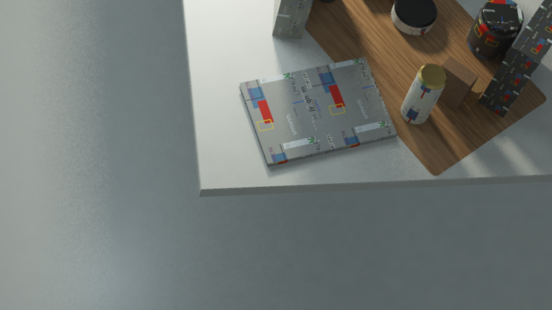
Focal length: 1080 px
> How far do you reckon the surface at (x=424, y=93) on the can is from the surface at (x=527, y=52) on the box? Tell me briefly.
Straight line: 0.19 m.
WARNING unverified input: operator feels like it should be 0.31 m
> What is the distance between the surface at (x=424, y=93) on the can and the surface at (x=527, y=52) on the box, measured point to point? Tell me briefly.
Somewhere around 0.19 m.
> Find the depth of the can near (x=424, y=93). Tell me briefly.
The depth is 1.89 m.
